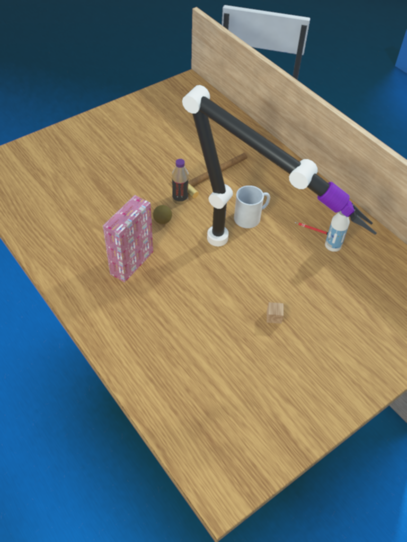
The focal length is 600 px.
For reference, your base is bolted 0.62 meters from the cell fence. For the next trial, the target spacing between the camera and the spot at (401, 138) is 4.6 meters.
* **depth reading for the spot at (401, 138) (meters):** 3.64
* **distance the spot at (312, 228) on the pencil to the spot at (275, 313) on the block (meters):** 0.4
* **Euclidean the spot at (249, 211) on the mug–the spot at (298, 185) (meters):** 0.45
